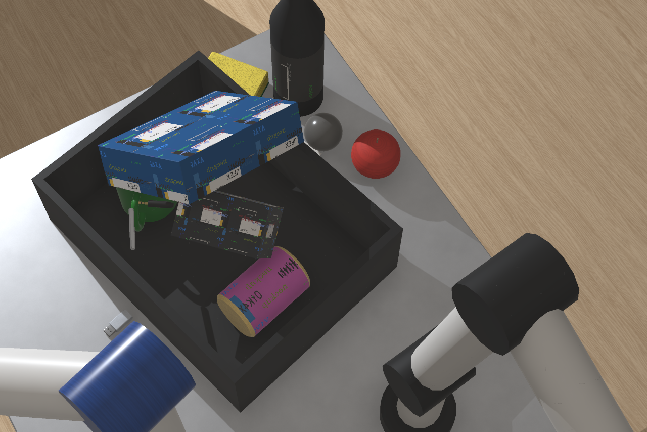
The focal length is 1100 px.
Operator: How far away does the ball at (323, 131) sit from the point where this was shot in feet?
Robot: 5.2 feet.
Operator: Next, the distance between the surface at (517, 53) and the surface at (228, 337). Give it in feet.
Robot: 4.1 feet.
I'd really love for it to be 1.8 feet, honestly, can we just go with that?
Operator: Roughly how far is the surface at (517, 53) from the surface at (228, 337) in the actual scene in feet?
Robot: 4.1 feet.
